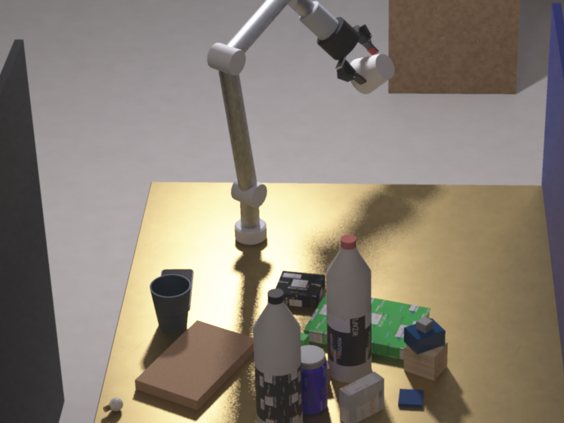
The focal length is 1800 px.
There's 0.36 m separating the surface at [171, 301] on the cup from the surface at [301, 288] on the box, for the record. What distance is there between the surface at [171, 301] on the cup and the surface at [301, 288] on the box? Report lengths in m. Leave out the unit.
0.36
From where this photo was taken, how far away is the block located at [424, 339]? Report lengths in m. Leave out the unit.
4.27
